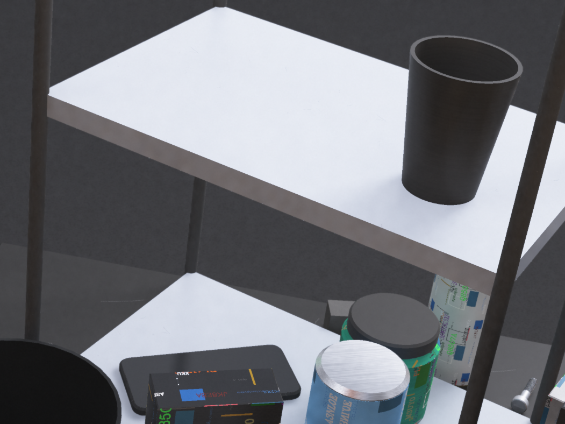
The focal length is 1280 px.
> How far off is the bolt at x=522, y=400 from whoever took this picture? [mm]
1162 mm
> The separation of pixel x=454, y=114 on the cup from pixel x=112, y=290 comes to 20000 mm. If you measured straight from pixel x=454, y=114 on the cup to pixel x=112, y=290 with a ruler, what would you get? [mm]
I think there's been a mix-up: it looks like 527 mm, not 20000 mm.
